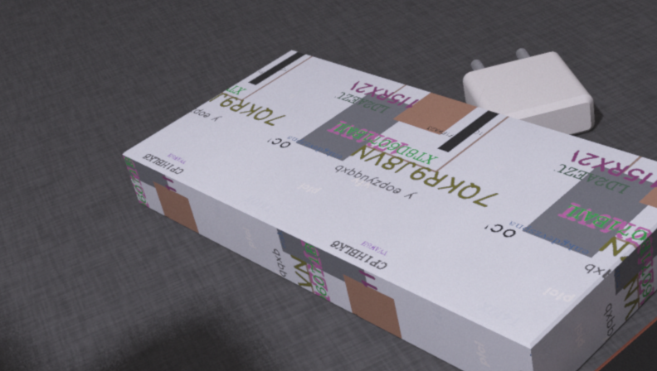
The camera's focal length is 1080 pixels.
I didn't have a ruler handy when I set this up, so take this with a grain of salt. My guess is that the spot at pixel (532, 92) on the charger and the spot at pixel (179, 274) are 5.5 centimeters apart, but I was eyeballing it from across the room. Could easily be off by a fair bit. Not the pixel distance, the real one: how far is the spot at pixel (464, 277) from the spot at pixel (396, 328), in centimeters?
From the spot at pixel (464, 277) to the spot at pixel (396, 328) it is 3 centimeters.
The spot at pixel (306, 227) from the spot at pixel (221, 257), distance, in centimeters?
From the spot at pixel (306, 227) to the spot at pixel (221, 257) it is 4.9 centimeters.
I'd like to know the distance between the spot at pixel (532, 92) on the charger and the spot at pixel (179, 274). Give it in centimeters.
The straight-line distance between the spot at pixel (532, 92) on the charger and the spot at pixel (179, 274) is 14.4 centimeters.
